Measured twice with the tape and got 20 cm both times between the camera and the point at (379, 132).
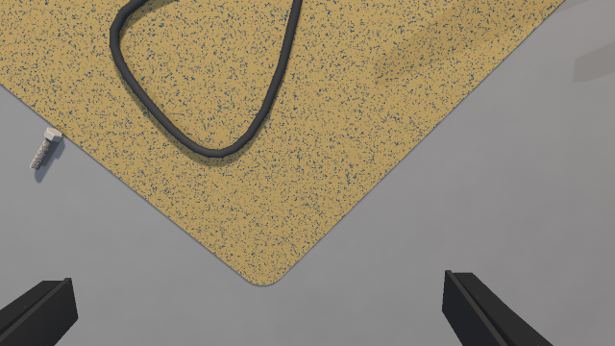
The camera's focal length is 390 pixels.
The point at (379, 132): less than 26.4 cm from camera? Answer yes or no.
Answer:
yes
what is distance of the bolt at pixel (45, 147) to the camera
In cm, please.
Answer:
around 19.4 cm
